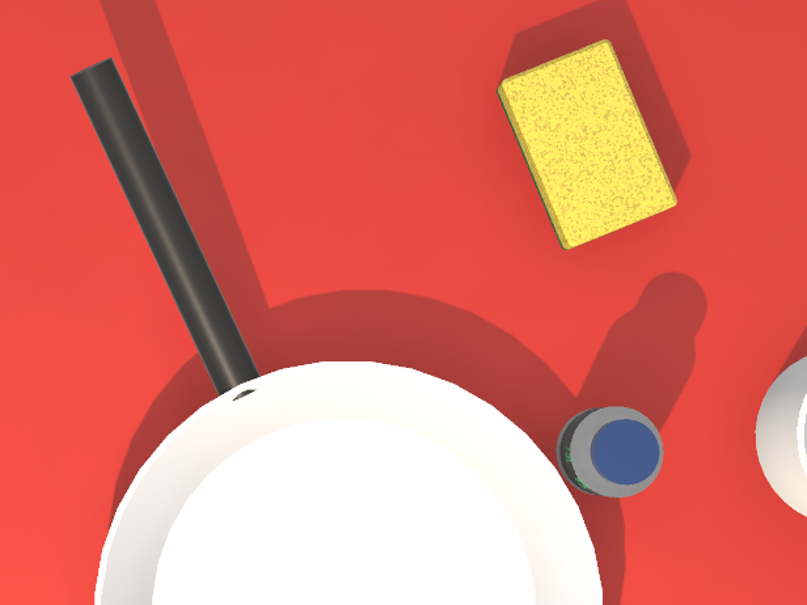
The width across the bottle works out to 0.04 metres.
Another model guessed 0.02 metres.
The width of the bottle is 0.04 metres.
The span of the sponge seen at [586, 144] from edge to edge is 0.06 metres.
